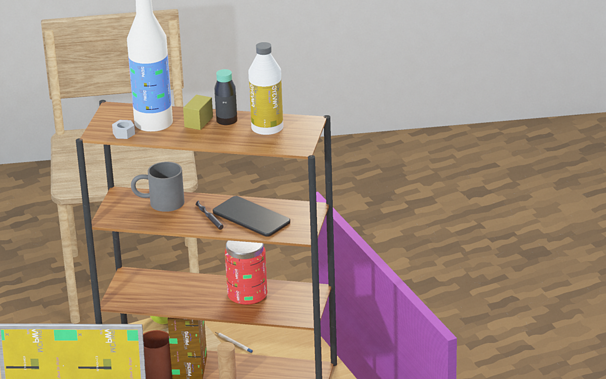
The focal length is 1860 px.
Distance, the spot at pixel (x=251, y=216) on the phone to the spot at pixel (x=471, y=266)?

approx. 2.34 metres

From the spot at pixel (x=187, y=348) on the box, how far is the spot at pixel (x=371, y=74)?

approx. 2.86 metres

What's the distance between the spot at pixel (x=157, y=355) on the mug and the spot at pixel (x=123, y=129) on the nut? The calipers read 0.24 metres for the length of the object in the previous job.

approx. 0.55 metres

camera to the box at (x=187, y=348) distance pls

approx. 3.92 metres

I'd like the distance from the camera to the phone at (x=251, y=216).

approx. 3.75 metres

